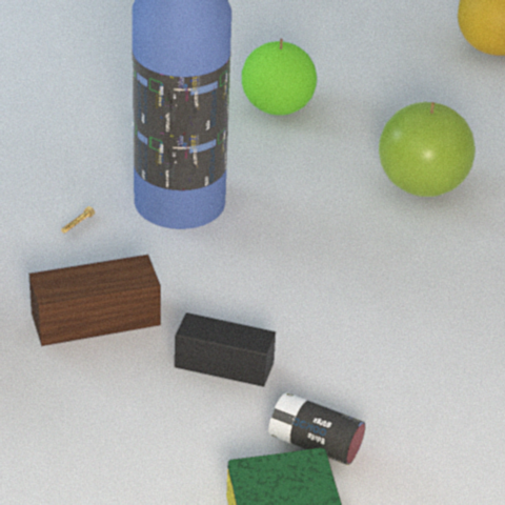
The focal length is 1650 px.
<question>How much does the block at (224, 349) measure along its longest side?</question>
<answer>about 7.4 cm</answer>
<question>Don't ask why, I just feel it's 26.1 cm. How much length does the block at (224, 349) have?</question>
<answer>about 7.4 cm</answer>
